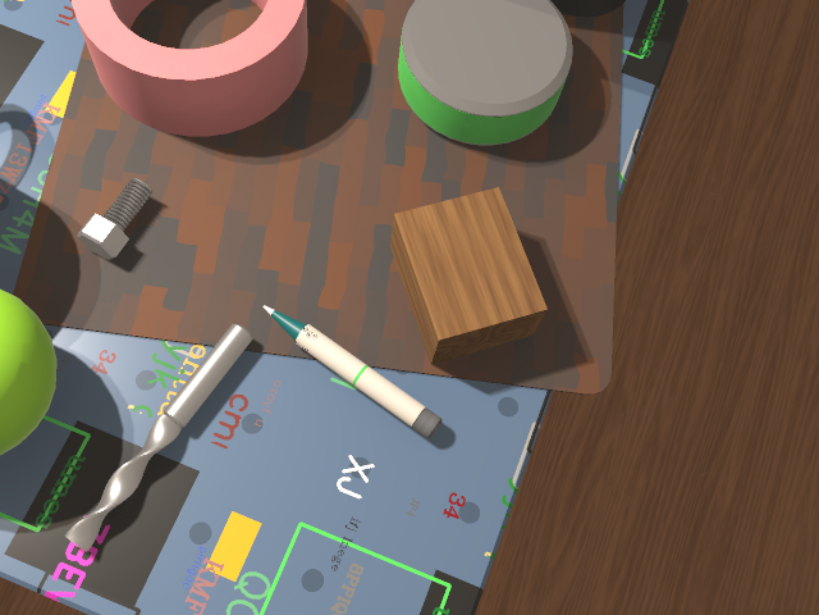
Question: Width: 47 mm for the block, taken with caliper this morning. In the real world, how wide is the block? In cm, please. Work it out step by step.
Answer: Physical size ≈ 4.7 cm (from the question)
No estimate is needed, so the answer is 4.7 cm.
